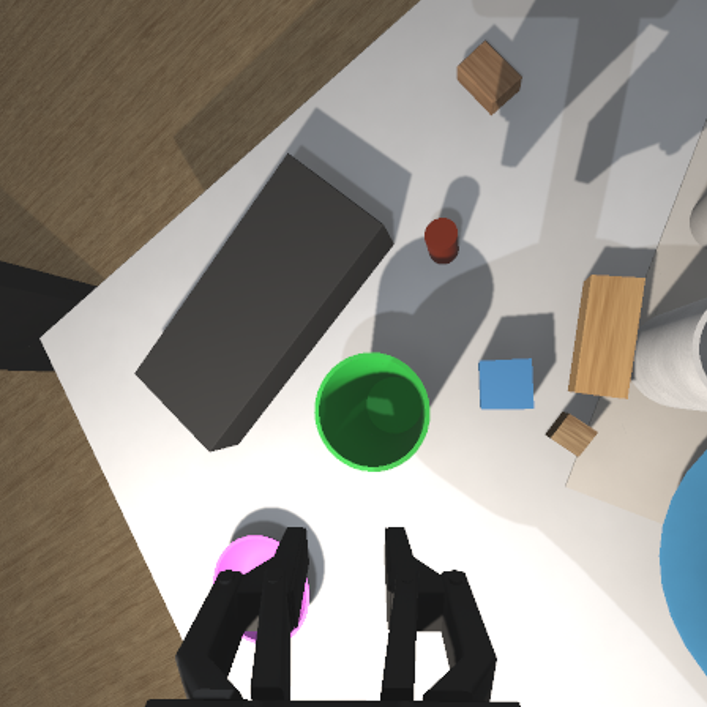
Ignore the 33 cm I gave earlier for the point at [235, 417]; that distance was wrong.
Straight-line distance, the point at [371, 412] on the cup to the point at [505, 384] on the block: 11 cm.
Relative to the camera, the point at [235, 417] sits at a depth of 31.4 cm.
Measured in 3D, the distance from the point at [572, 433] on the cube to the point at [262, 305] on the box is 24.7 cm.
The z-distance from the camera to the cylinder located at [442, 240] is 28.5 cm.
